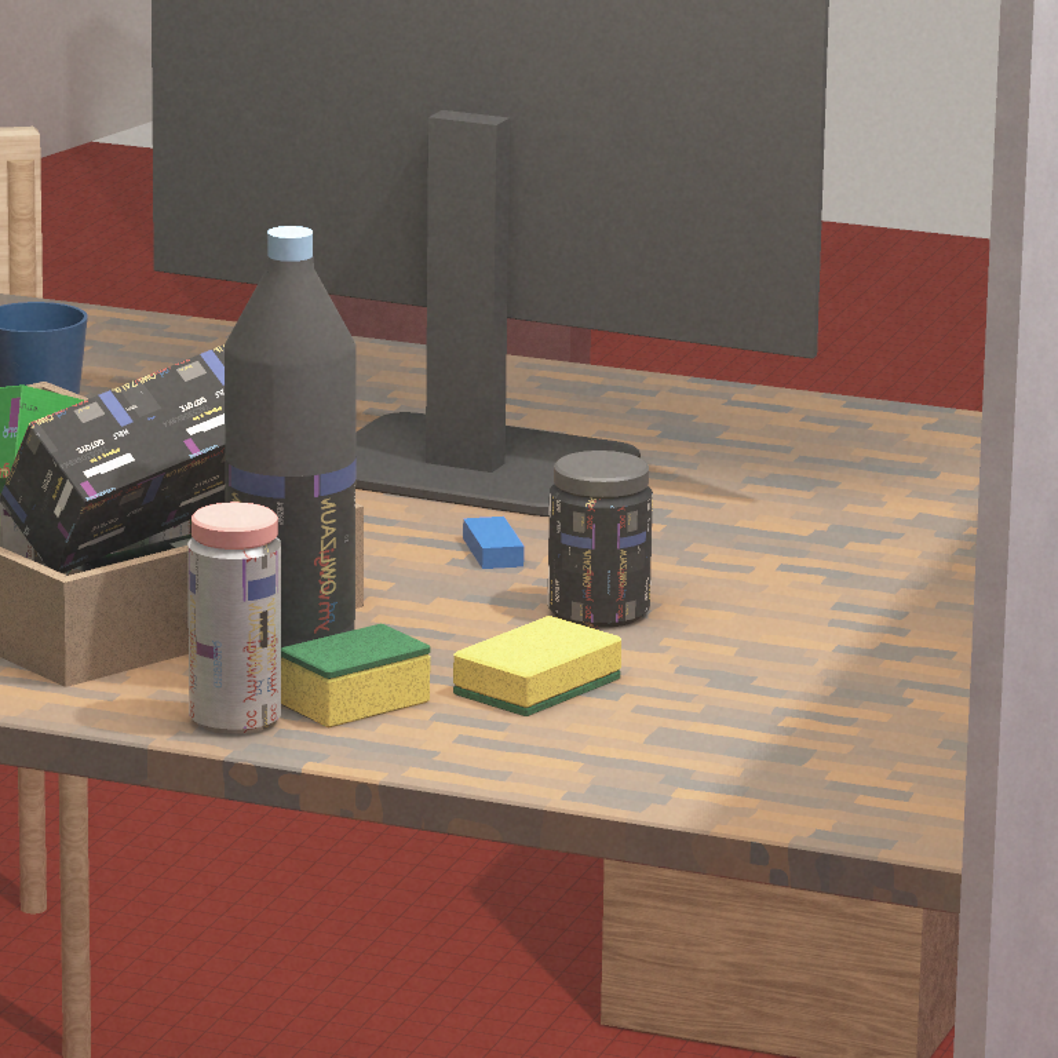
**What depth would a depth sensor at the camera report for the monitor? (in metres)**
3.86m

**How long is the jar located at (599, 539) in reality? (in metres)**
0.12m

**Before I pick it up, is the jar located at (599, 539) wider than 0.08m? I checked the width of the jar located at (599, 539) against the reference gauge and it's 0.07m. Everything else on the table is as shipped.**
no

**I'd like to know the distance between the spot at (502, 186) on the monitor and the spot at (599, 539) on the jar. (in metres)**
0.37m

